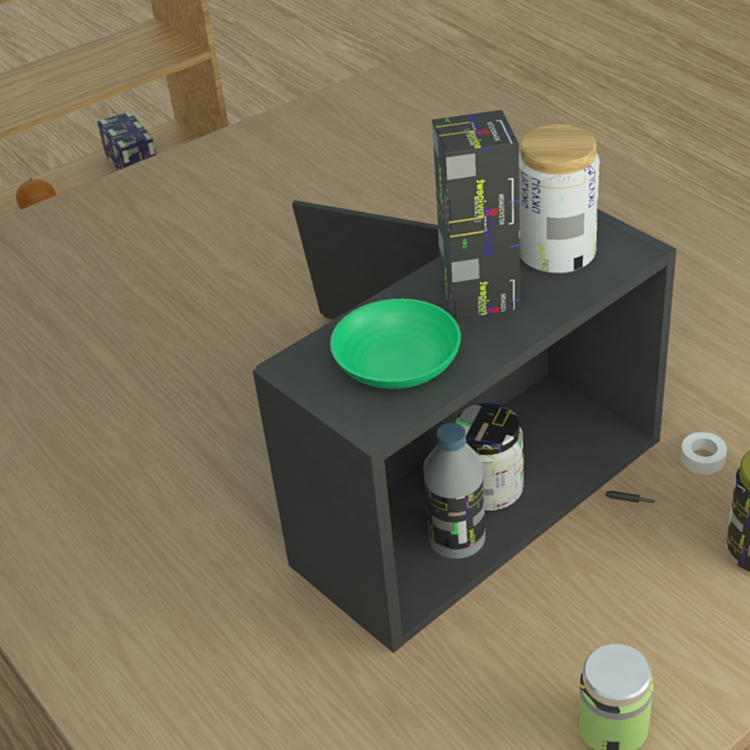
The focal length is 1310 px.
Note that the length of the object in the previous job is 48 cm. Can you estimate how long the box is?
I'd say 21 cm.
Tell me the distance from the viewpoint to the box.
I'd estimate 126 cm.
